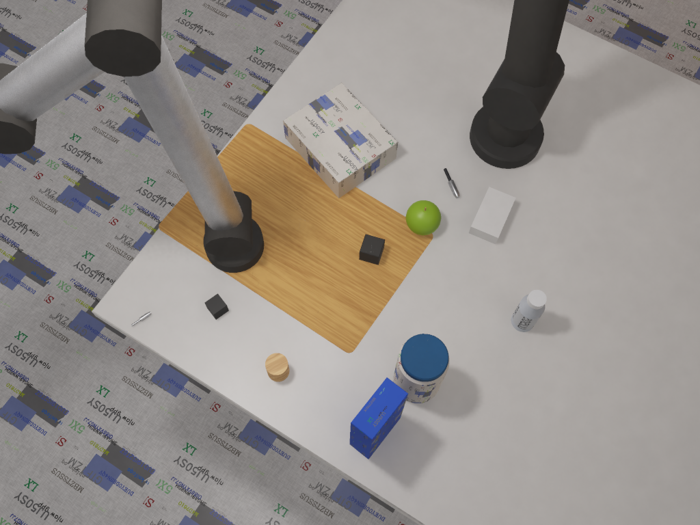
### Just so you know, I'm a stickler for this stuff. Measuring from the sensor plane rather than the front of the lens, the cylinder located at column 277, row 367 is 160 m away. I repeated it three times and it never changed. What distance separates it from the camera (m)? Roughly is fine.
160 m can't be right. It looks like about 1.3 m.

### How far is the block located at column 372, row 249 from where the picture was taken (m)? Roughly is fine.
1.4 m

